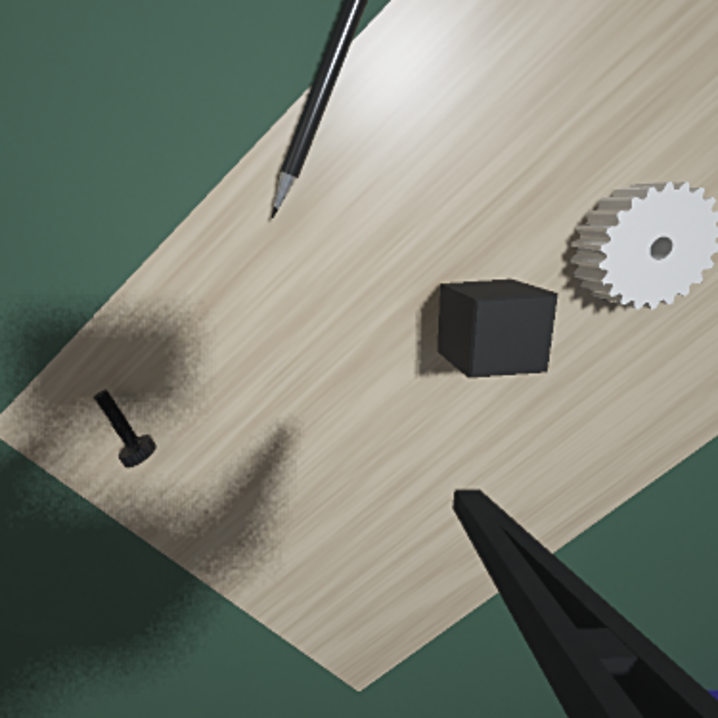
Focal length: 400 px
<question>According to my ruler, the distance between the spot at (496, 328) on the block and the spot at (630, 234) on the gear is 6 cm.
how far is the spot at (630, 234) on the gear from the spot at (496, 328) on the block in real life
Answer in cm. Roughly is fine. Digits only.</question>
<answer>6</answer>
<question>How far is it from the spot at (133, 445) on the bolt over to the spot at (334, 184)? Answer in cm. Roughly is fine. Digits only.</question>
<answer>12</answer>
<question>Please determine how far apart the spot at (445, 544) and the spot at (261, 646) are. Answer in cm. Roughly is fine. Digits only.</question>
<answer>11</answer>
